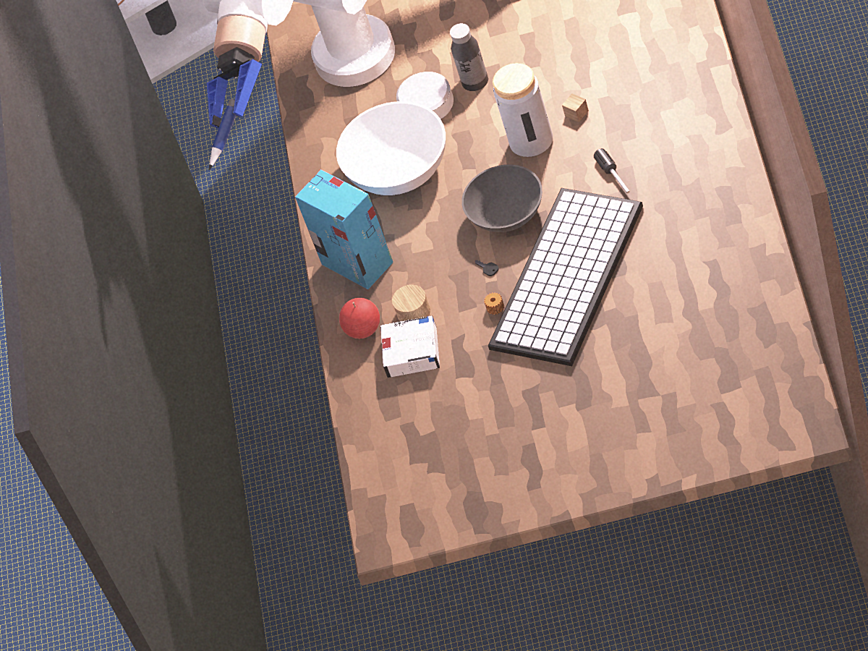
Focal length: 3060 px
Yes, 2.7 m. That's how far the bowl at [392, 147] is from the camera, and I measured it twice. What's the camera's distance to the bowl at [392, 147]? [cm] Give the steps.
Distance = 270.0 cm (from the question)
So the depth is 270.0 cm.
